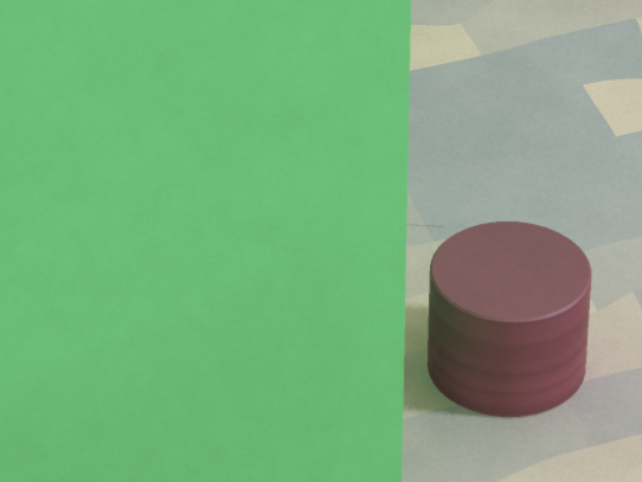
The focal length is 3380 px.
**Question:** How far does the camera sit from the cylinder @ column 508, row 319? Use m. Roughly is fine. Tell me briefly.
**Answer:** Roughly 0.67 m from the viewpoint.

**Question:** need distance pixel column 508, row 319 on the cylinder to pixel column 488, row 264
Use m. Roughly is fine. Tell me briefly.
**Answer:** About 0.02 m.

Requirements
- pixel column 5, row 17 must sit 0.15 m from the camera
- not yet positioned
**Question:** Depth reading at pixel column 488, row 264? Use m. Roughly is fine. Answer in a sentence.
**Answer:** It's 0.69 m away.

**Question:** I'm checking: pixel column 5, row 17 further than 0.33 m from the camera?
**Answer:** Yes

